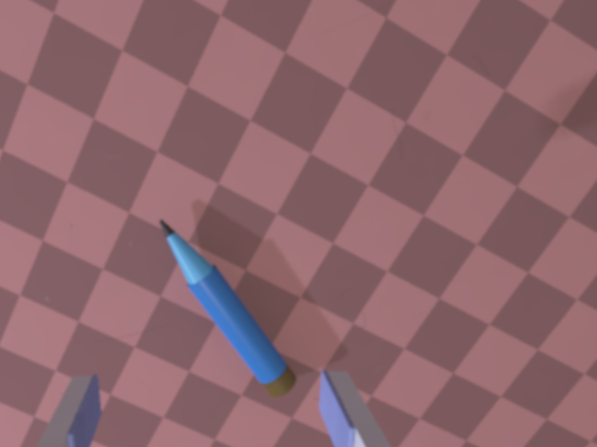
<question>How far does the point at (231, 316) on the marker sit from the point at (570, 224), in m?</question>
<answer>0.152 metres or so.</answer>
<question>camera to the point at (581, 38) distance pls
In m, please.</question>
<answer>Somewhere near 0.219 metres.</answer>
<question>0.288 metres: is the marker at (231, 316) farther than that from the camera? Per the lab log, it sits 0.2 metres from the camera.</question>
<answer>no</answer>
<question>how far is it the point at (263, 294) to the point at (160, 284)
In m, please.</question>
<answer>Straight line: 0.046 metres.</answer>
